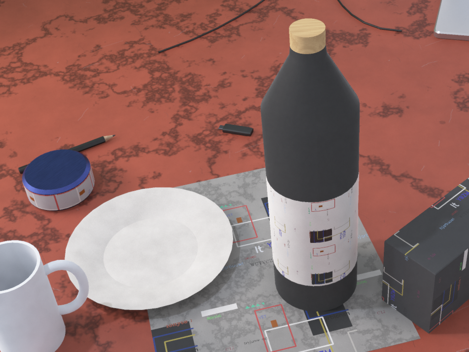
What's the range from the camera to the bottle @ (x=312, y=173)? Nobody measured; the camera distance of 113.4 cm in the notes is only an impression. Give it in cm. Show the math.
Actual size ≈ 8.5 cm
Edge pixels: (265, 165), (358, 165)
Size in pixels = 358 - 265 = 93 px
Focal length ≈ 800 px
Depth = focal length * actual size / size in pixels = 800 * 8.5 / 93 = 73.1 cm
